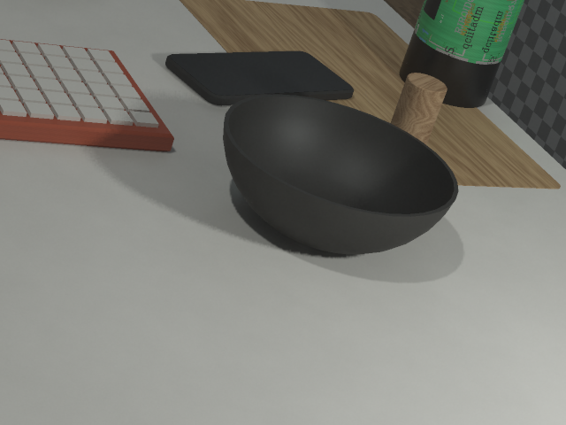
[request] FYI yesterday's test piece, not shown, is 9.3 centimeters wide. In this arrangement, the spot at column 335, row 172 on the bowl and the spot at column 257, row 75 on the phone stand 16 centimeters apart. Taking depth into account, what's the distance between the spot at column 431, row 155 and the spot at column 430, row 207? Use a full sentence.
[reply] The Euclidean distance from the spot at column 431, row 155 to the spot at column 430, row 207 measures 4.2 centimeters.
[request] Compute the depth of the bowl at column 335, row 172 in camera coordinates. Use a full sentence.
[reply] The distance between the lens and the bowl at column 335, row 172 is 122.9 centimeters.
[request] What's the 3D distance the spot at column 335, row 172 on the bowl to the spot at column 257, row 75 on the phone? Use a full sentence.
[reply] The Euclidean distance from the spot at column 335, row 172 on the bowl to the spot at column 257, row 75 on the phone measures 16 centimeters.
